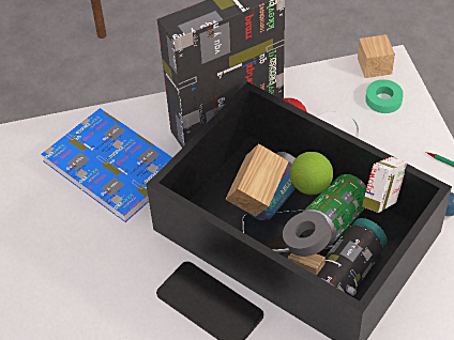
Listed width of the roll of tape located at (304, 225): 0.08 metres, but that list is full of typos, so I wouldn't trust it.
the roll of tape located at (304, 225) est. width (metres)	0.07
